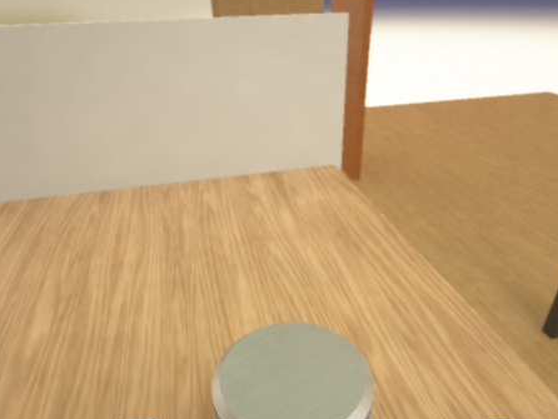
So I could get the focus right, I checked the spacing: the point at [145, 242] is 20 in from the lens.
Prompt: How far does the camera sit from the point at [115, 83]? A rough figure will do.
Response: It's 23 in away.

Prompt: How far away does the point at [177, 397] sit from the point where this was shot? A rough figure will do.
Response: Depth: 12 in.

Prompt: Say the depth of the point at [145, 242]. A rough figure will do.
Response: That's 20 in.

